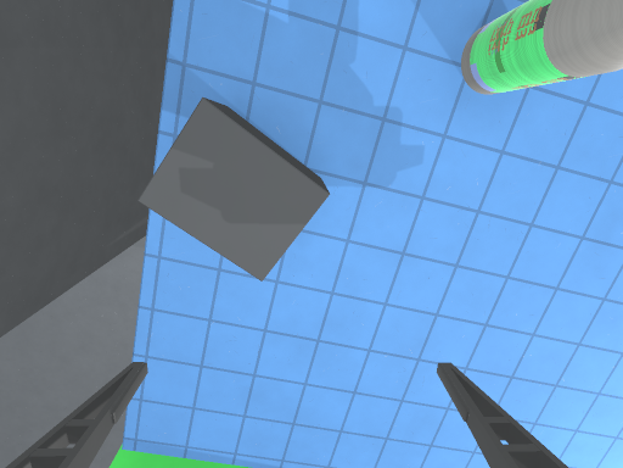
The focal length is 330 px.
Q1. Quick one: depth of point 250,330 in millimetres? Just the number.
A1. 342

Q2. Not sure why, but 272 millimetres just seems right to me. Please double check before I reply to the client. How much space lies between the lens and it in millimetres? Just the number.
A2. 342

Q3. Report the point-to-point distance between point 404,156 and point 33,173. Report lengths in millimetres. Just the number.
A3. 535

